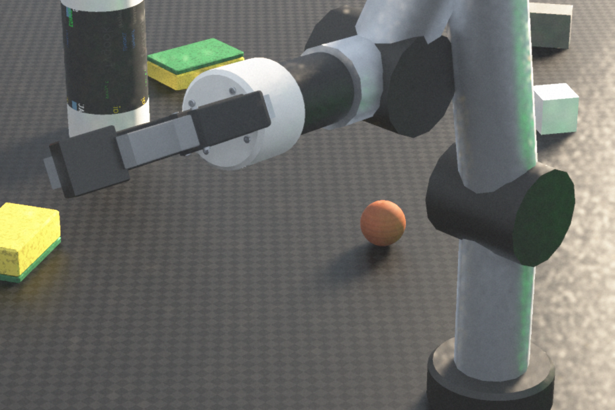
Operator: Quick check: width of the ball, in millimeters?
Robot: Roughly 42 millimeters
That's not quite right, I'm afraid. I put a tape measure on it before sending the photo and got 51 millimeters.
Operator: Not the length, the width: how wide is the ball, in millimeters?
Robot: 51 millimeters
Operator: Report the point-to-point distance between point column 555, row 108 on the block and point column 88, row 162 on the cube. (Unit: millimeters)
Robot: Roughly 1166 millimeters
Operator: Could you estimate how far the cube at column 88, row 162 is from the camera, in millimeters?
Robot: Roughly 1108 millimeters
